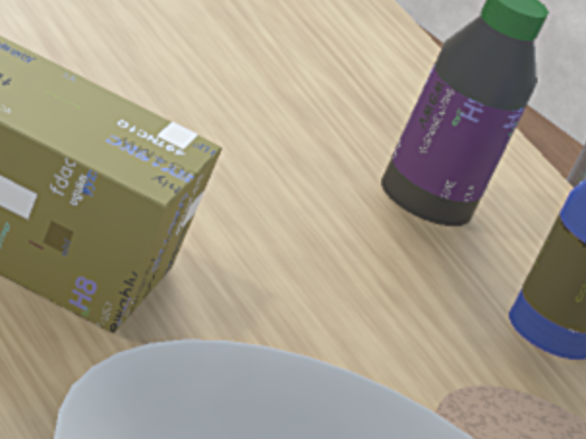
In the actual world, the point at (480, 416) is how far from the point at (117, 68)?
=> 28.7 cm.
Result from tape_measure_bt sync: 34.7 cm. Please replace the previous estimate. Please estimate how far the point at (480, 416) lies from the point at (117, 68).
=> 34.7 cm.
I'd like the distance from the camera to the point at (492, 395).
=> 128.6 cm.
